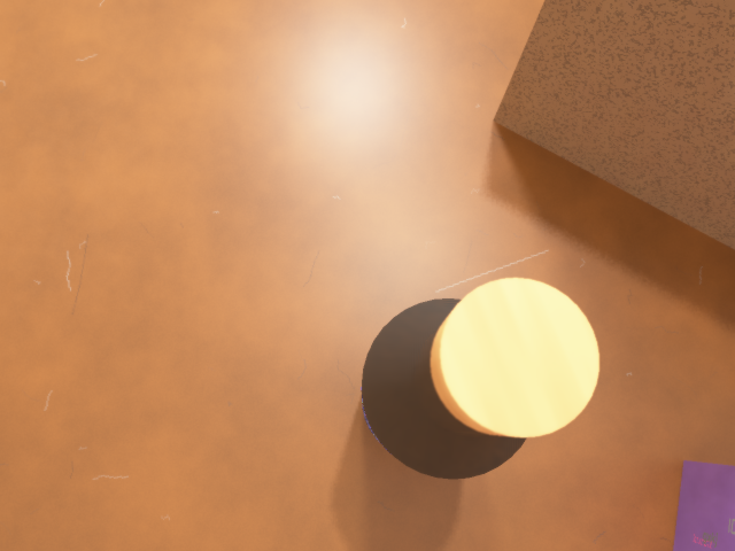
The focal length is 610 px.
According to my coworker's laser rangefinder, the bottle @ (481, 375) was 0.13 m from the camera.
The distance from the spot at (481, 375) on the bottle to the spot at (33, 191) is 0.39 m.
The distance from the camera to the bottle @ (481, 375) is 0.13 m.
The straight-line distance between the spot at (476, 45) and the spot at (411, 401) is 0.33 m.
